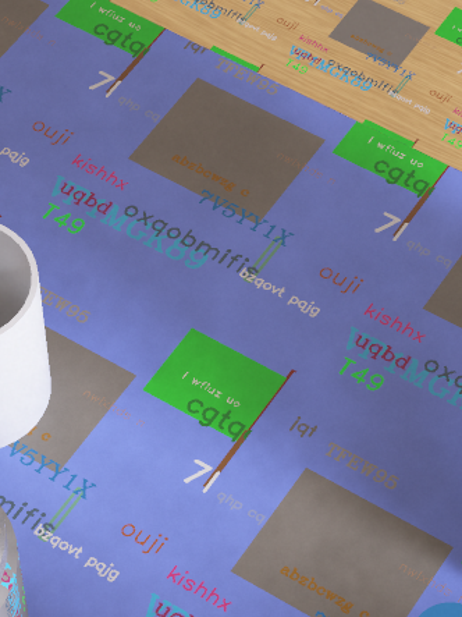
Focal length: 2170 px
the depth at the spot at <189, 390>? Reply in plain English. Its depth is about 1070 millimeters.
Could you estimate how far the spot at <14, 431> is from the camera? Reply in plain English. 1045 millimeters from the camera.
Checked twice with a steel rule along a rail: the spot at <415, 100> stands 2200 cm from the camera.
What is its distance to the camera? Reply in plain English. About 2206 millimeters, going by the photo. Is 2200 cm a typo?
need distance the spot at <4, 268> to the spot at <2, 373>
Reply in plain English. I get 61 millimeters.
